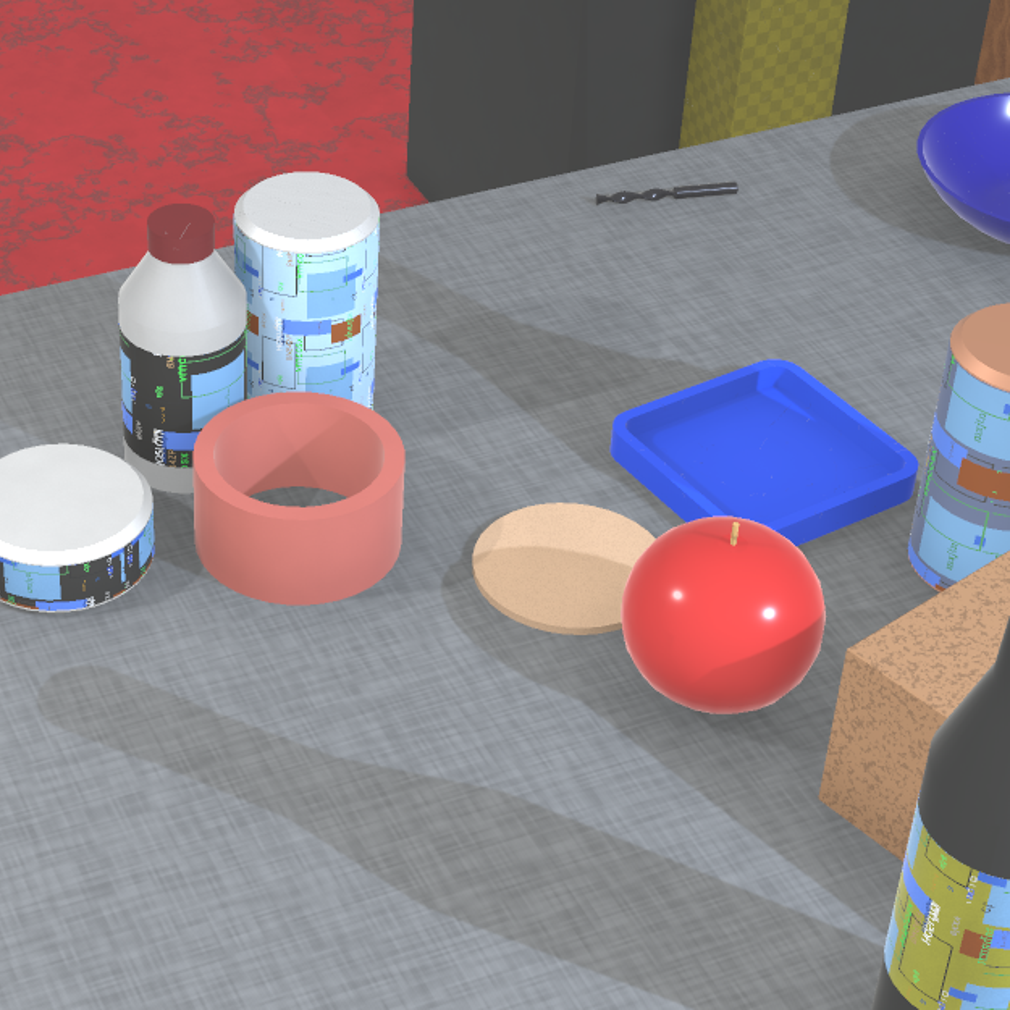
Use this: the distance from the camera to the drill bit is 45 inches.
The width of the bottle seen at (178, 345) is 2 inches.
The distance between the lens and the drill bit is 45 inches.
